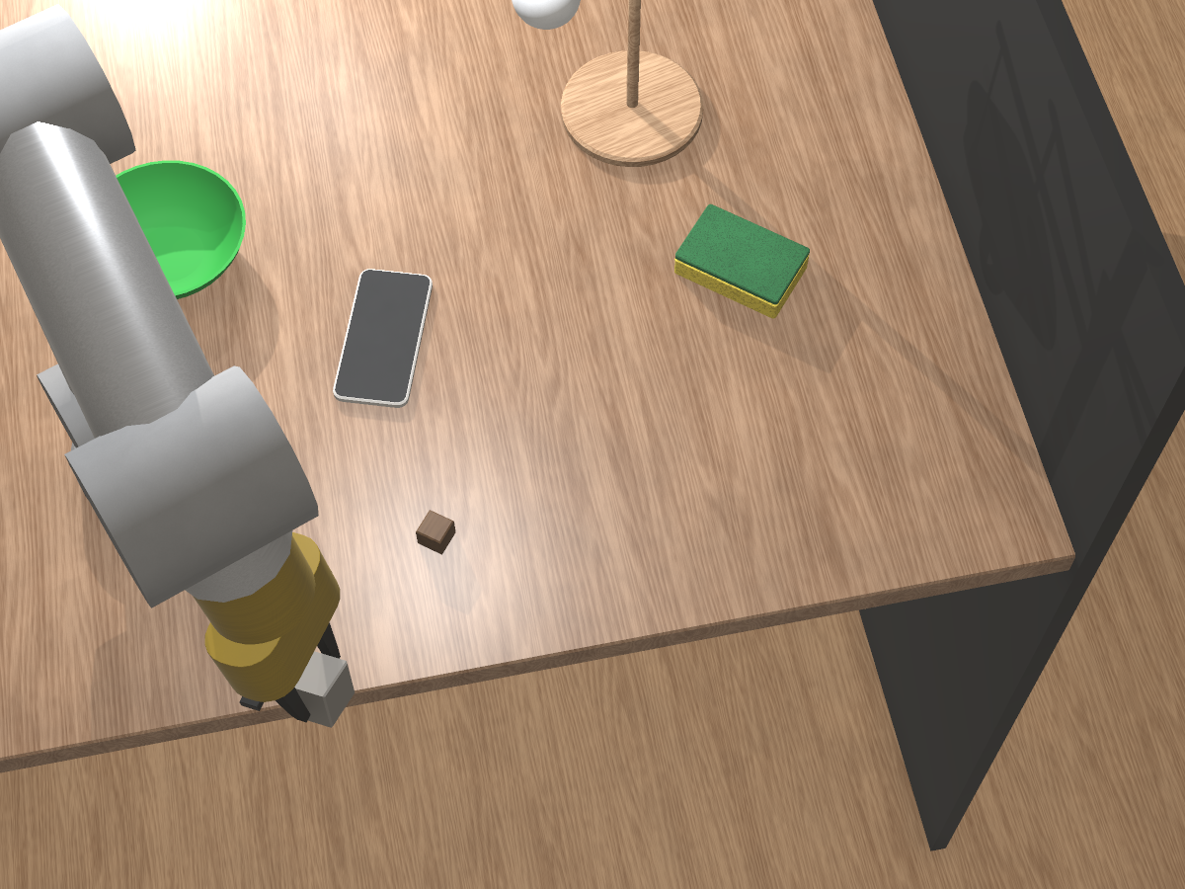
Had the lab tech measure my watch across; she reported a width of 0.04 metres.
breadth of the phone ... 0.07 metres
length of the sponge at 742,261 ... 0.11 metres
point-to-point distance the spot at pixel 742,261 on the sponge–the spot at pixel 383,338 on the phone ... 0.34 metres
